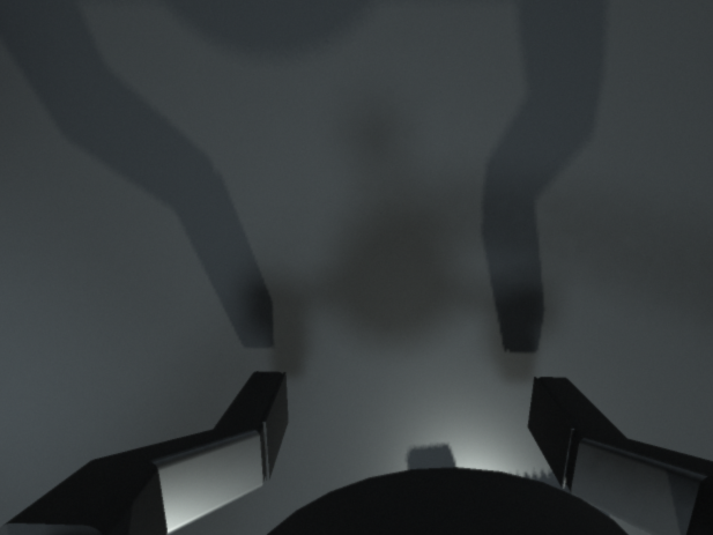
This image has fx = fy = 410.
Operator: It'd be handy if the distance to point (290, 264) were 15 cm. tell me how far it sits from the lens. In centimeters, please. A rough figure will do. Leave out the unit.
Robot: 11
